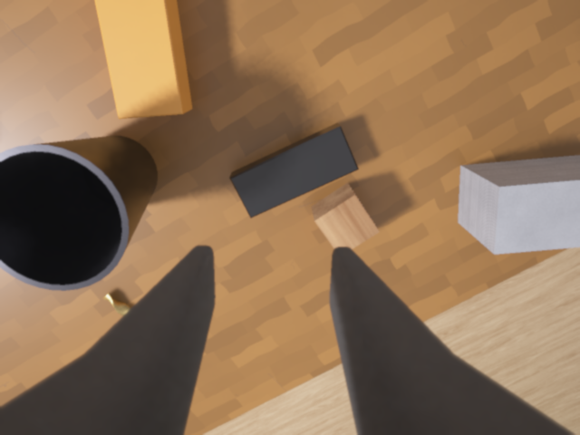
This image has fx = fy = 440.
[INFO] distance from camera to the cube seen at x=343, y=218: 0.28 metres
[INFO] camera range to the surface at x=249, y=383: 0.36 metres
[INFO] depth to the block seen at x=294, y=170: 0.28 metres
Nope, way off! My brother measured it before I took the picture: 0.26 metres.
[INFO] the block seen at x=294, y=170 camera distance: 0.26 metres
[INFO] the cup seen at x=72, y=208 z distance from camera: 0.25 metres
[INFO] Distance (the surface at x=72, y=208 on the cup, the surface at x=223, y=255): 0.1 metres
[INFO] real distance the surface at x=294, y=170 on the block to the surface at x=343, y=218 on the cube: 0.04 metres
